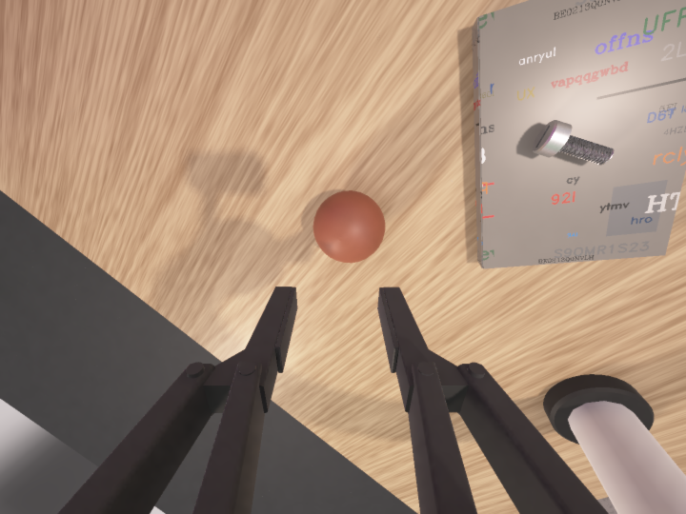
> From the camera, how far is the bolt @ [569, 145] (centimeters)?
18.5 cm
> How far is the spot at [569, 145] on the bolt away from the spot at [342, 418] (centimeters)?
42.3 cm
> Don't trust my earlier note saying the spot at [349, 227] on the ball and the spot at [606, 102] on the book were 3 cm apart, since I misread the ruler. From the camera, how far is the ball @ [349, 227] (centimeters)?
21.5 cm
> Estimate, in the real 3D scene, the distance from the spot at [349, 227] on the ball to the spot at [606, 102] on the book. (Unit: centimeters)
19.8 cm
